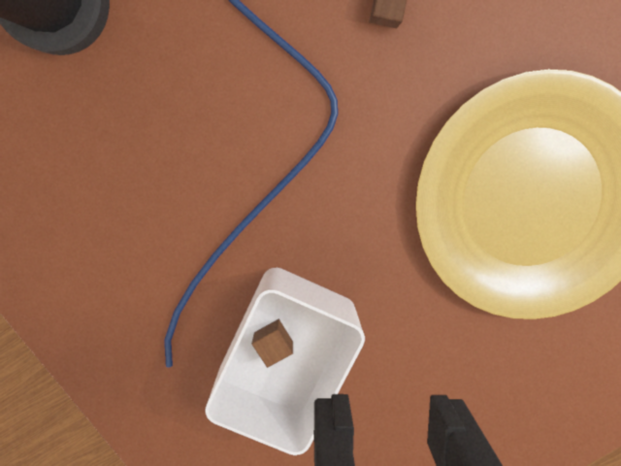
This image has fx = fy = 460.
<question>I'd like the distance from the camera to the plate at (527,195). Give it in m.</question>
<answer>0.43</answer>
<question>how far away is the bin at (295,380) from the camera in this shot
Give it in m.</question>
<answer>0.46</answer>
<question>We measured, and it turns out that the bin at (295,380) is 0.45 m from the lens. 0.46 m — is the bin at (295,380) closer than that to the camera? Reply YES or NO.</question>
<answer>YES.</answer>
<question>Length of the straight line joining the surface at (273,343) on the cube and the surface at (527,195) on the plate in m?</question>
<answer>0.27</answer>
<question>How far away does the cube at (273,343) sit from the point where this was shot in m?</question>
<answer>0.41</answer>
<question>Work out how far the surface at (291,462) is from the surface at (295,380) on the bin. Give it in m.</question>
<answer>0.09</answer>
